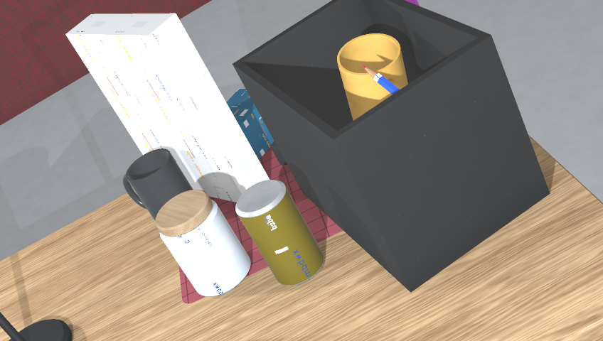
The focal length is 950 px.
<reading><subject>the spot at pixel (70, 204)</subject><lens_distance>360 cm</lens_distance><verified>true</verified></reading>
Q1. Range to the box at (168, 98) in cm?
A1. approximately 127.9 cm

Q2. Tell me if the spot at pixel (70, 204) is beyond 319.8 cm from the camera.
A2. yes

